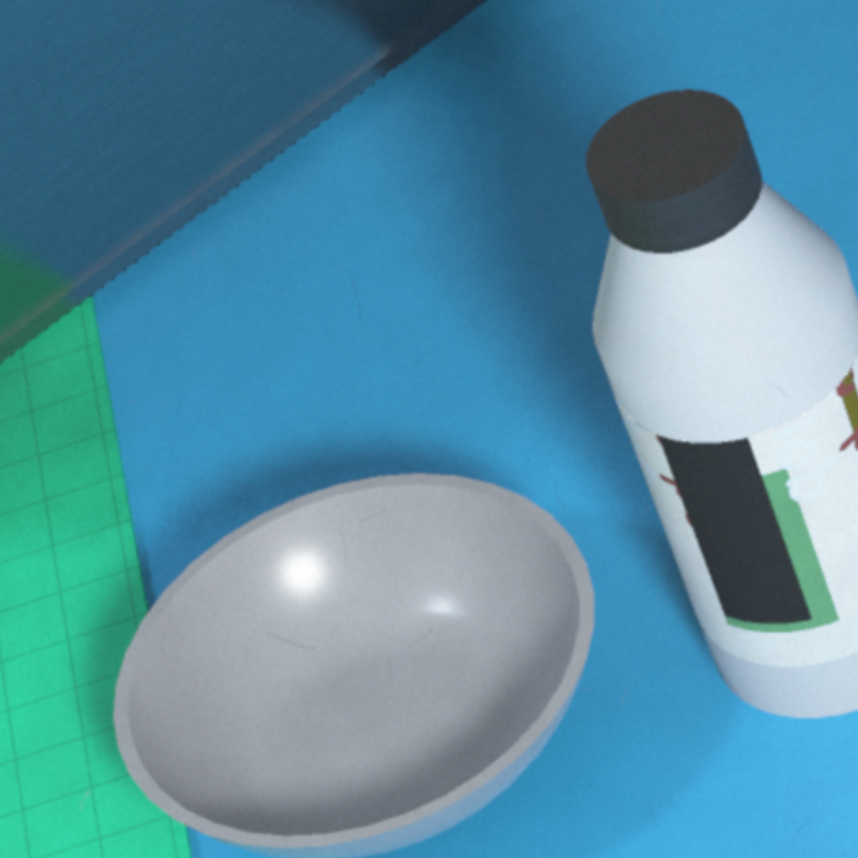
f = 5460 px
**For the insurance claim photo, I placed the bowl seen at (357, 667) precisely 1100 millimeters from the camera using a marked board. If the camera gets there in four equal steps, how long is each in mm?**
It works out to 275 millimeters.

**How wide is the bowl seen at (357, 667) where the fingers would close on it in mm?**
The width of the bowl seen at (357, 667) is 98 millimeters.

